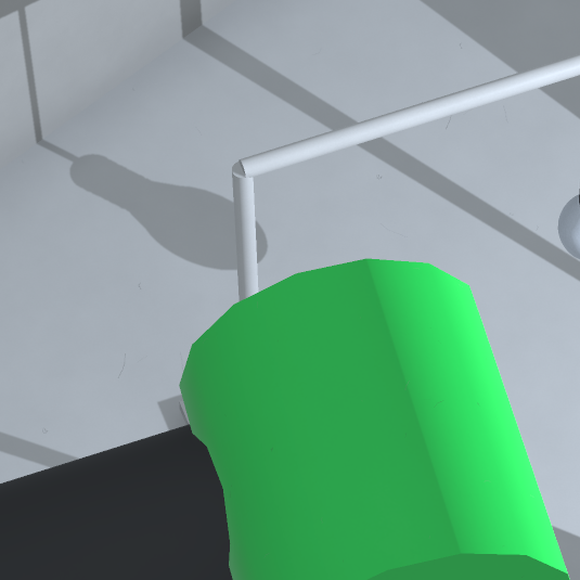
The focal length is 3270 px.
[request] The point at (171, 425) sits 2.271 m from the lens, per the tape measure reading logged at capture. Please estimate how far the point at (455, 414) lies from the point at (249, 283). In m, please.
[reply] Straight line: 0.903 m.
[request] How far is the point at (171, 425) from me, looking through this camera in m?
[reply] The depth is 2.271 m.
